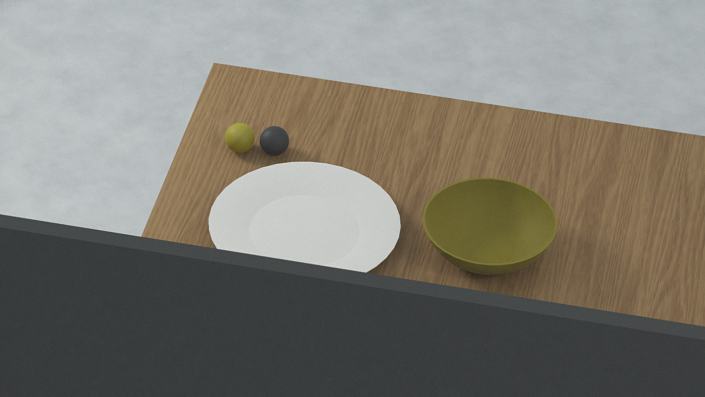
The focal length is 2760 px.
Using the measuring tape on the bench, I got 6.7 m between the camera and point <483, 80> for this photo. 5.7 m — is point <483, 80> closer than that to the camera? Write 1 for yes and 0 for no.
0

